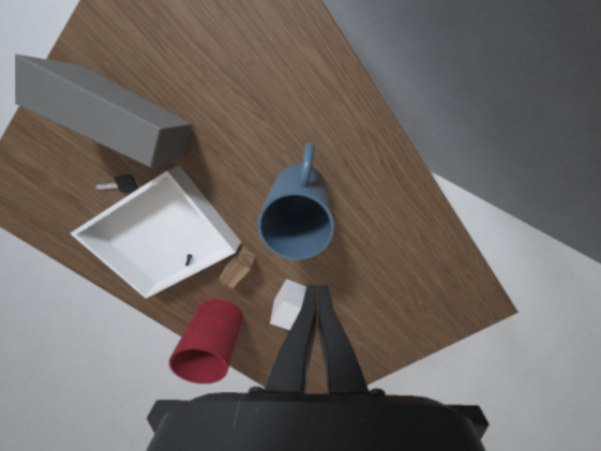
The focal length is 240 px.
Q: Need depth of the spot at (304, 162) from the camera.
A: 224 mm.
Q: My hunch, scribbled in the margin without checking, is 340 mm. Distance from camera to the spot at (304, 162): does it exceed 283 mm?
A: Nope.
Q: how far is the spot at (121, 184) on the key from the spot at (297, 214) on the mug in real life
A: 241 mm.
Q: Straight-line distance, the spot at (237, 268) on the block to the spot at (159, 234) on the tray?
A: 132 mm.
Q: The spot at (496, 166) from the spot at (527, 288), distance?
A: 1348 mm.
